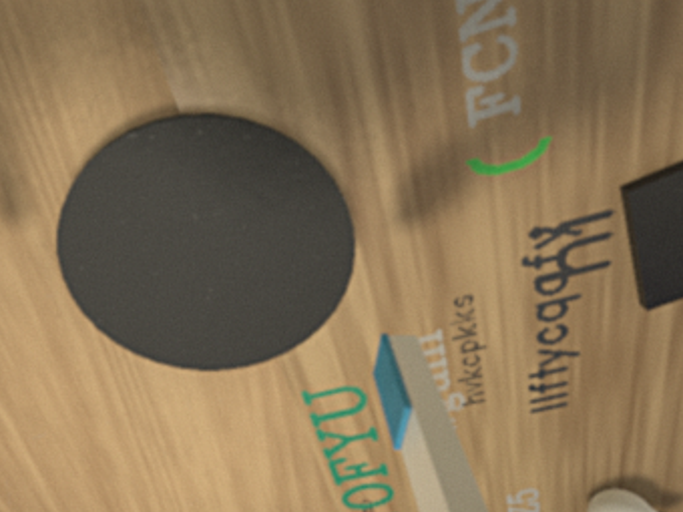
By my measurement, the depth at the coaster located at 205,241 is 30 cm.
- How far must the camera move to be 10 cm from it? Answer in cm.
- 20 cm
